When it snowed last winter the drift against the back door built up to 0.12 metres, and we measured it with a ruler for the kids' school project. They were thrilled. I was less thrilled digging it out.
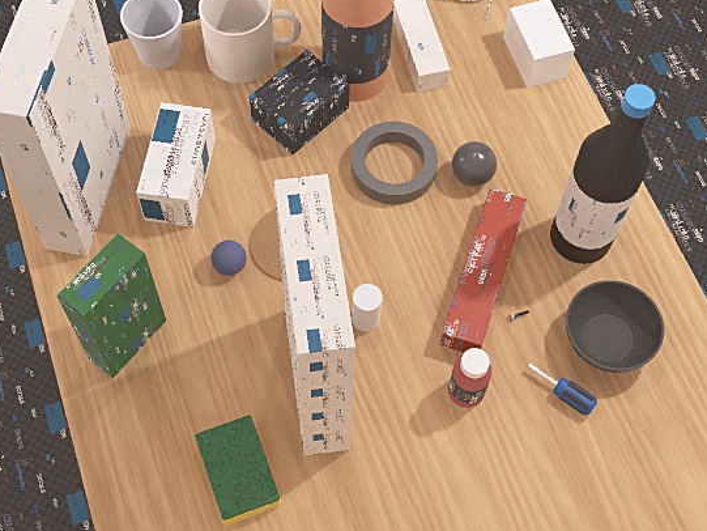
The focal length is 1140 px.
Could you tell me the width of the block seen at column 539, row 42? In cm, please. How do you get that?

Distance ≈ 148.5 cm
Edges: (512, 54), (564, 30)
Size in pixels = √((564 − 512)² + (54 − 30)²) = 57 px
True size = distance × size in pixels ÷ focal length = 148.5 × 57 ÷ 1140 = 7.4 cm
